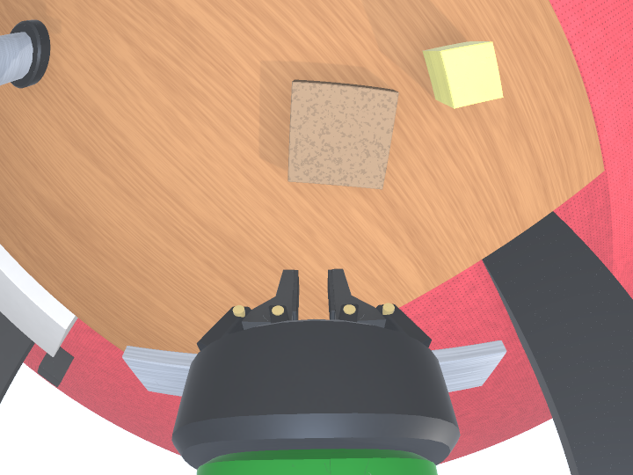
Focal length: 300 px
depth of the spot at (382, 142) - 265 mm
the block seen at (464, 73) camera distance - 200 mm
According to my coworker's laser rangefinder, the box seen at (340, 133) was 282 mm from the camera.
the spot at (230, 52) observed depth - 259 mm
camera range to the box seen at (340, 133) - 282 mm
